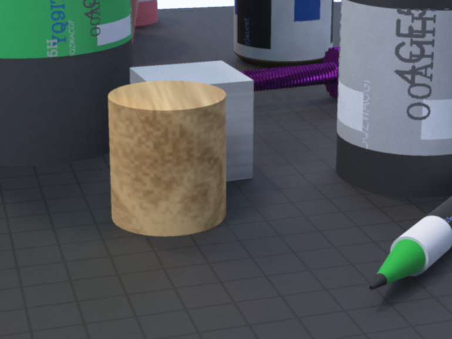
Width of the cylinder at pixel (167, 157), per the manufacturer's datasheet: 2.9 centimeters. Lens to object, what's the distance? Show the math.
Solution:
Actual span = 2.9 cm (from the question)
Edge pixels: (110, 158), (225, 158)
Span in pixels = 225 - 110 = 115 px
Focal length ~ 1000 px
Distance = focal length * actual span / span in pixels = 1000 * 2.9 / 115 = 25.2 cm
